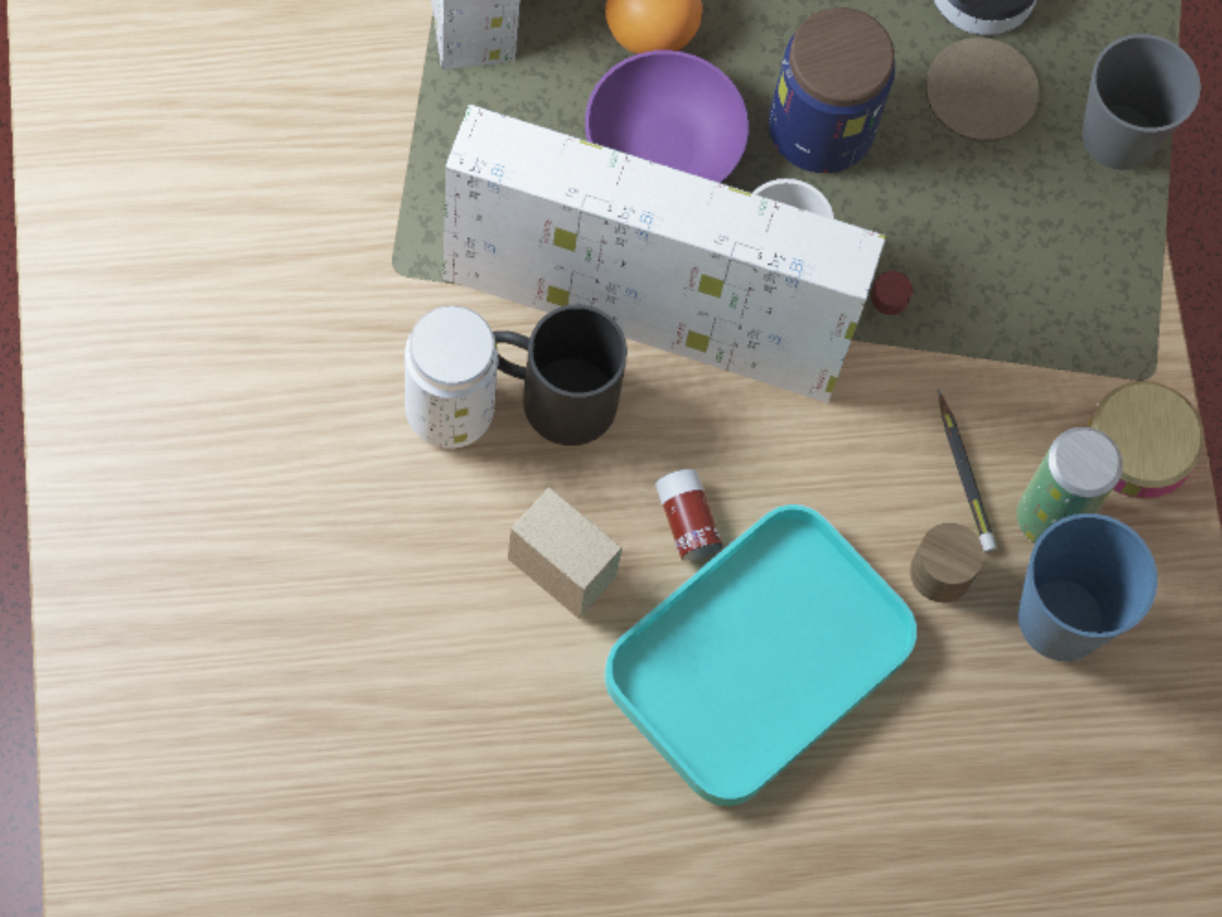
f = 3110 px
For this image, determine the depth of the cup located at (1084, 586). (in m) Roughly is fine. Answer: 2.3 metres
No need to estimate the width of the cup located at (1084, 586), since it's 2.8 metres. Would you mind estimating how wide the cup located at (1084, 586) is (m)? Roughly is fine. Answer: I think there's been a mix-up: it looks like 0.1 metres, not 2.8 metres.
